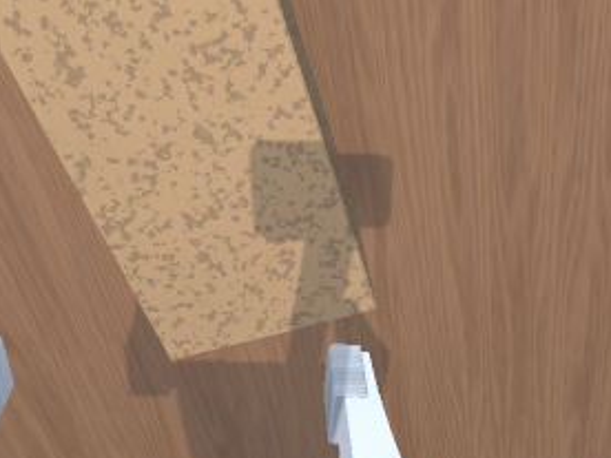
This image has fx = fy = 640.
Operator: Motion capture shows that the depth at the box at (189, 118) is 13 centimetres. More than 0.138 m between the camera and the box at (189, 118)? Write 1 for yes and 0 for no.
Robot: 0
